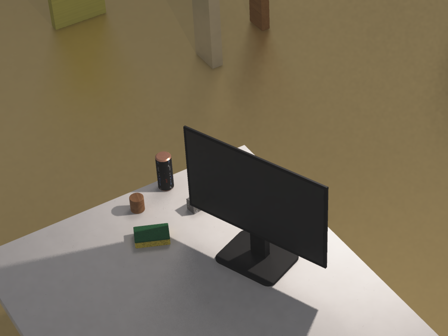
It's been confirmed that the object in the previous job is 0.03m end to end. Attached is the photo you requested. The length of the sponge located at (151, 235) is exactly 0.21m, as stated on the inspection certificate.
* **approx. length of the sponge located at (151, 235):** 0.21m
